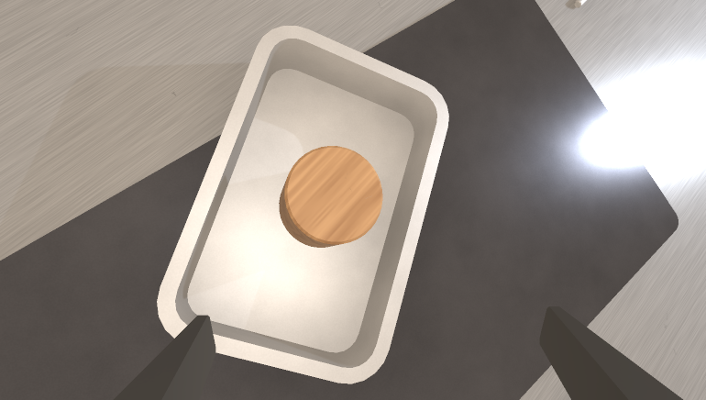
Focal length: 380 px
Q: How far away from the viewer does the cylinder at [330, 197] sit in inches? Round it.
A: 8 inches
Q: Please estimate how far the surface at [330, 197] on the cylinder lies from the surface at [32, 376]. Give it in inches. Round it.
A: 7 inches
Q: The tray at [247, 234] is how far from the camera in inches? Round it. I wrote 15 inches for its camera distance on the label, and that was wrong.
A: 9 inches
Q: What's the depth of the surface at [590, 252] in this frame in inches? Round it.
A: 11 inches
